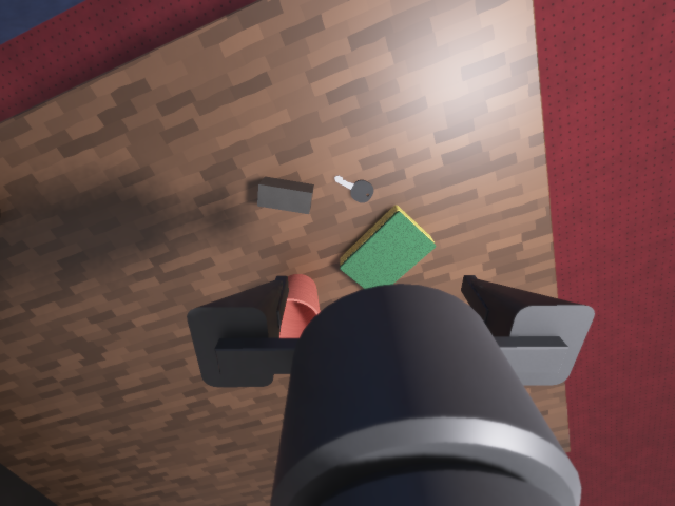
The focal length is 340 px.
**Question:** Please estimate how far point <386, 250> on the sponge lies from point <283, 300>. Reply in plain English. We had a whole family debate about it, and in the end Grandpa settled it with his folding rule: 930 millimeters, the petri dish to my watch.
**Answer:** Measured point to point, point <386, 250> on the sponge and point <283, 300> are 293 millimeters apart.

